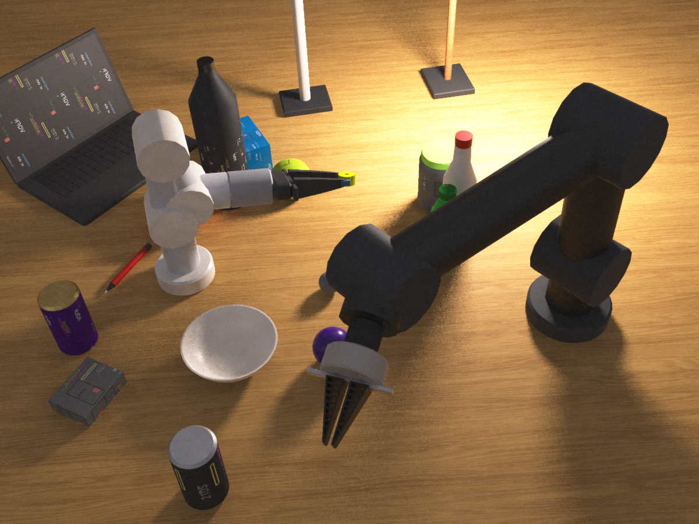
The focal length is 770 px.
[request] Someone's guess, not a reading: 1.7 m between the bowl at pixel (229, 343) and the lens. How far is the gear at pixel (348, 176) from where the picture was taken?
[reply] 1.347 m
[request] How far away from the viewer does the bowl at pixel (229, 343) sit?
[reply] 1.288 m
